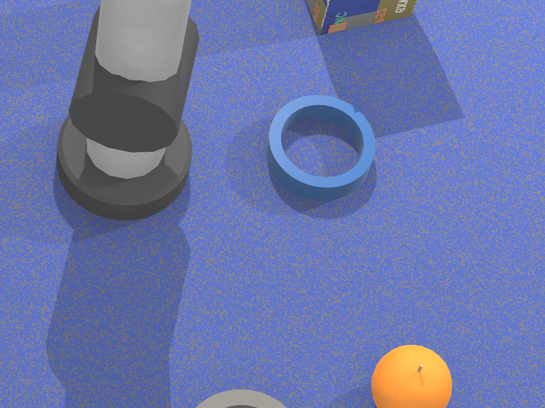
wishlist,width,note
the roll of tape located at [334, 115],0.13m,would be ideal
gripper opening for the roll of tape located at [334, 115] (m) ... 0.1
